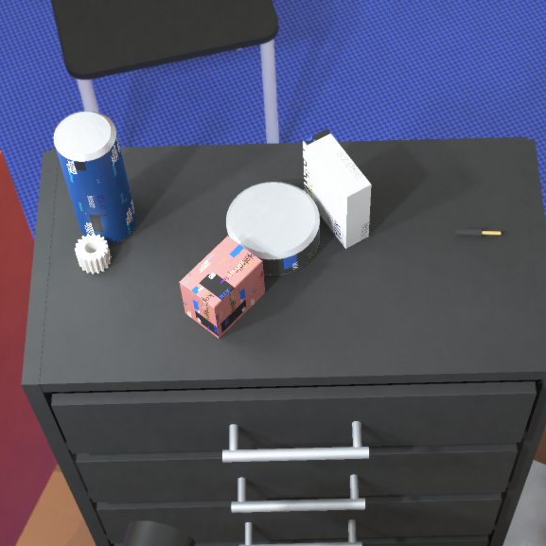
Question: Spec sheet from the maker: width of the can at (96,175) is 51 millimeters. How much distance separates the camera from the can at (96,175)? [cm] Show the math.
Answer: Real size ~ 5.1 cm (as stated)
Endpoints: (67, 185), (125, 170)
Size in the image = sqrt((125 - 67)**2 + (185 - 170)**2) = 60 px
Focal length ~ 1270 px
Distance from the camera = focal length * real size / size in the image = 1270 * 5.1 / 60 = 108.0 cm
